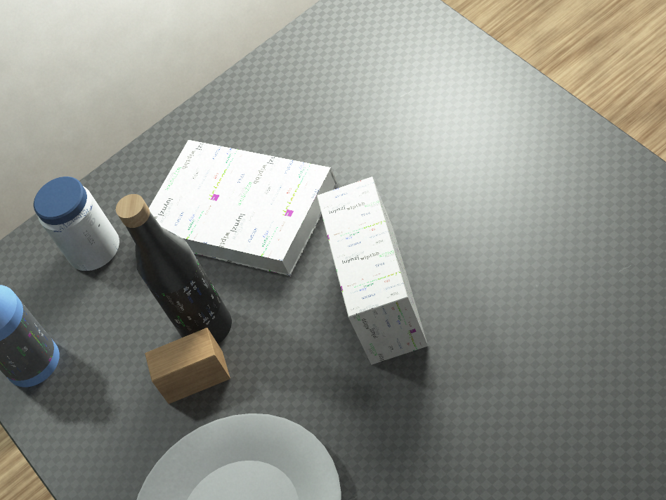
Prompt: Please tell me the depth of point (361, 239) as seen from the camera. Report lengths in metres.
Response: 1.51 metres

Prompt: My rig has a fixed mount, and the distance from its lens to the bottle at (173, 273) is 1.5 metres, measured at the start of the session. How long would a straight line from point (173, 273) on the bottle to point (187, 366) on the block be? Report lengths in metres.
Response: 0.11 metres

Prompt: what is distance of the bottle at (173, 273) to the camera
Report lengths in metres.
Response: 1.5 metres

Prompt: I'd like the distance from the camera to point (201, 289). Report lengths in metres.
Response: 1.54 metres

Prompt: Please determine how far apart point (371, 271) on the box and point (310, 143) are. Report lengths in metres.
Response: 0.31 metres

